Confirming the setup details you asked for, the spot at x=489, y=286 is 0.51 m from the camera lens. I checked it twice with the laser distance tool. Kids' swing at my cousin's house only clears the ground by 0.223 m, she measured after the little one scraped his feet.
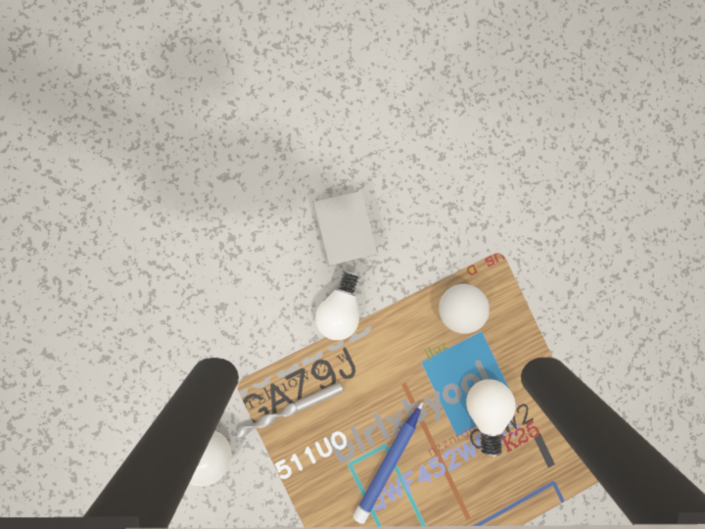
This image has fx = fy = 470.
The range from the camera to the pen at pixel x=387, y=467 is 0.479 m.
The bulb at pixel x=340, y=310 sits 0.452 m from the camera.
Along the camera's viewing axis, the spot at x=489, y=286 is 0.51 m out.
